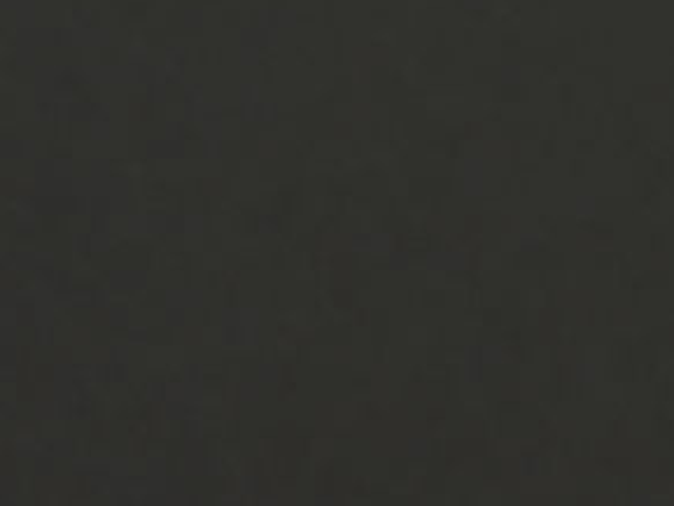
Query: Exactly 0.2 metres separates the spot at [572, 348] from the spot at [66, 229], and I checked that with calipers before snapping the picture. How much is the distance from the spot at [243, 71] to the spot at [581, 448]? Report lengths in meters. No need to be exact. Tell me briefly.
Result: 0.2 metres
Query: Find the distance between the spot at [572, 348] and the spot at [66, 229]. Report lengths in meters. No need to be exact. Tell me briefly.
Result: It comes to 0.2 metres.
